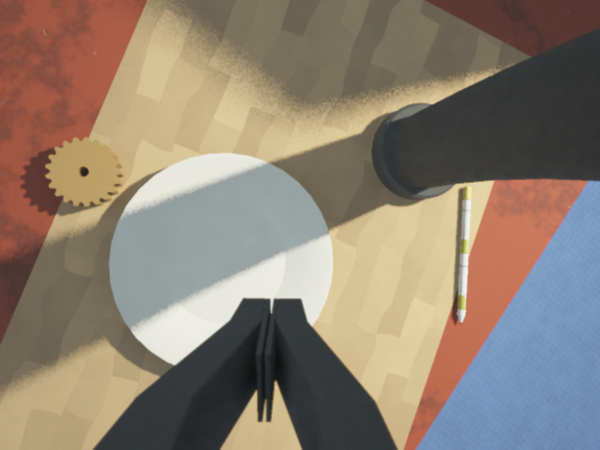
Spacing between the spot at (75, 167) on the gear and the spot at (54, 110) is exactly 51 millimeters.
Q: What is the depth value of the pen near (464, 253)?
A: ~396 millimeters
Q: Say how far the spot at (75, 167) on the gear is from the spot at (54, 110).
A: 51 millimeters
